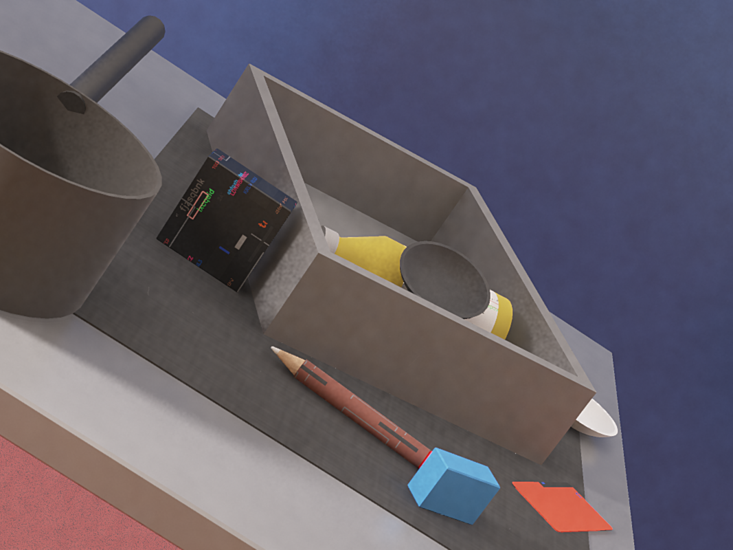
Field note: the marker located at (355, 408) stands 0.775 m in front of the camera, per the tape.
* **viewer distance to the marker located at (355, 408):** 0.775 m.
